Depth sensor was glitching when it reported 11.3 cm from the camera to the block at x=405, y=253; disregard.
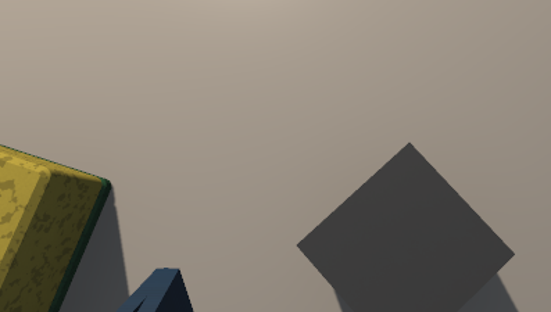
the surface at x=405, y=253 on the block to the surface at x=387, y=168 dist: 2.6 cm
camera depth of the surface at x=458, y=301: 14 cm
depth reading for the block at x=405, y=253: 14.6 cm
